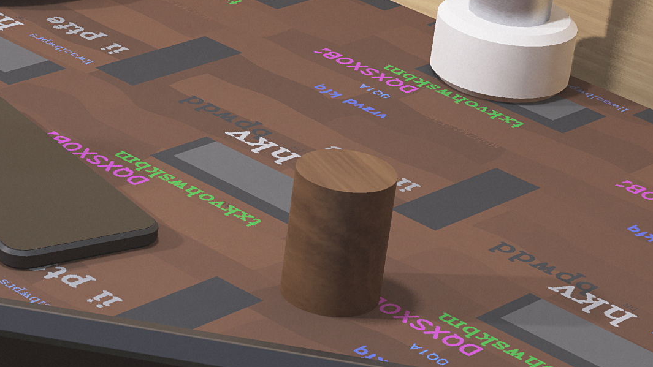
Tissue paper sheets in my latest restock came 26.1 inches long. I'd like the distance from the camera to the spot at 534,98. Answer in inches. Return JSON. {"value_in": 46.5}
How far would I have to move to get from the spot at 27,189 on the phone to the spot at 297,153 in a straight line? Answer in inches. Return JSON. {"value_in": 5.5}
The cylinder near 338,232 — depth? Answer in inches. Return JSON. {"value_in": 37.1}
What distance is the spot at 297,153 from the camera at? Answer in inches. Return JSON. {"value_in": 43.2}
